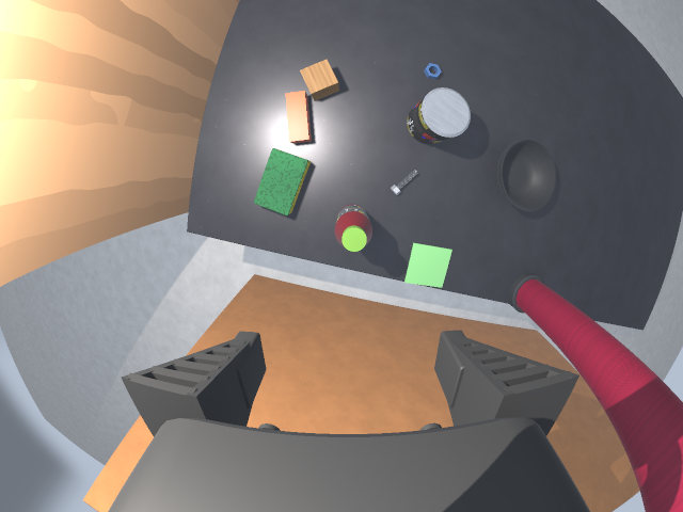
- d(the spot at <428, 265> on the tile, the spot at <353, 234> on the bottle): 9.1 inches
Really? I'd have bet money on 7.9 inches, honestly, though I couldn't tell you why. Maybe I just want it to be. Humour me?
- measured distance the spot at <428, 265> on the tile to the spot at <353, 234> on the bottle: 9.1 inches
